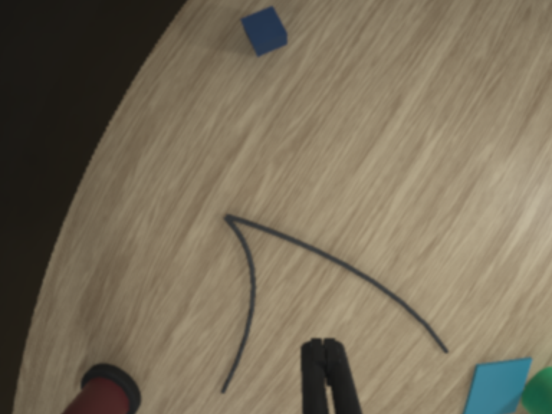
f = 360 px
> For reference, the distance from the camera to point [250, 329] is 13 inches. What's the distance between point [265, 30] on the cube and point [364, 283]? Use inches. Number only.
9.5
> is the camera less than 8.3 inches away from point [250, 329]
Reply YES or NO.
NO.
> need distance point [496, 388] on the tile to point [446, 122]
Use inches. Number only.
12
